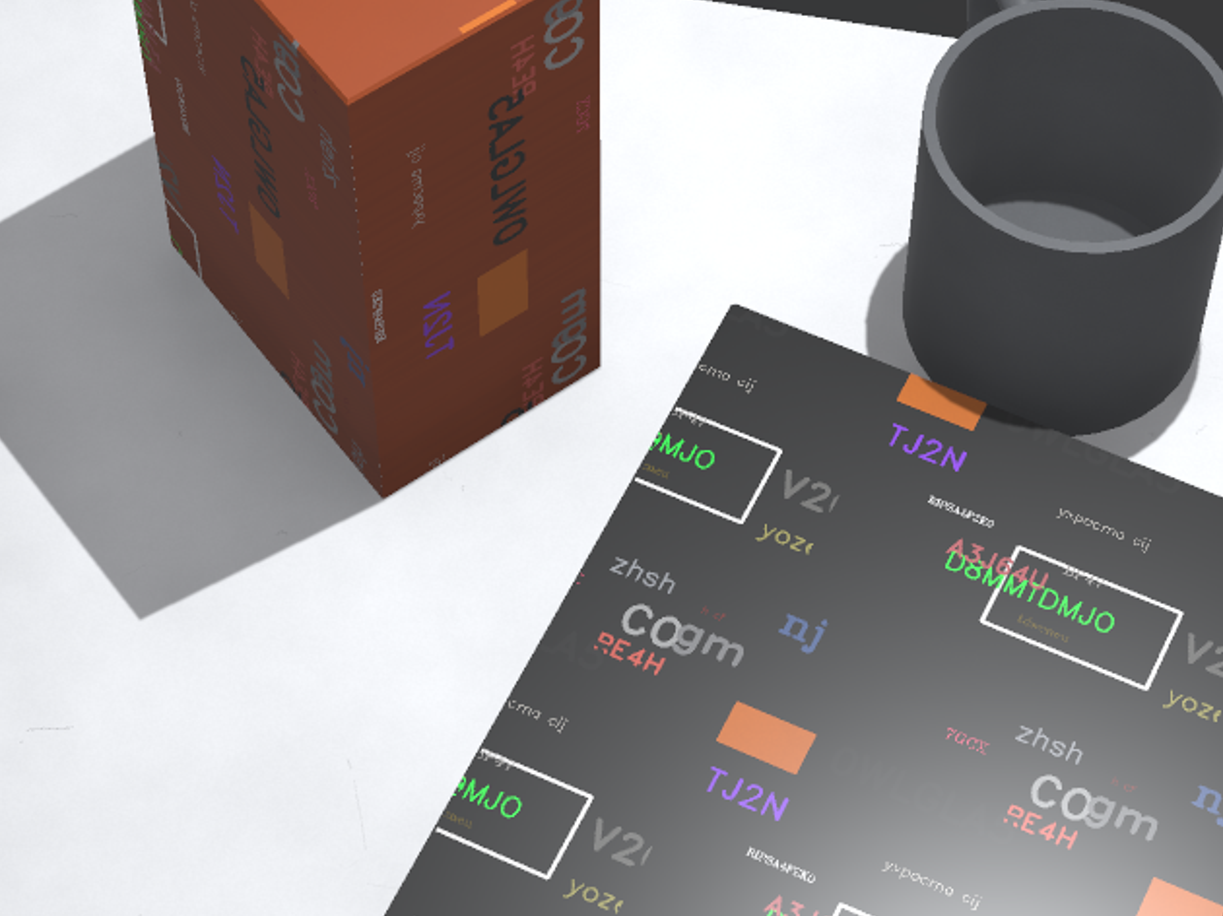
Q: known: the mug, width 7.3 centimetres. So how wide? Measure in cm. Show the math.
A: Real size: about 7.3 cm (given)
So the width is 7.3 cm.
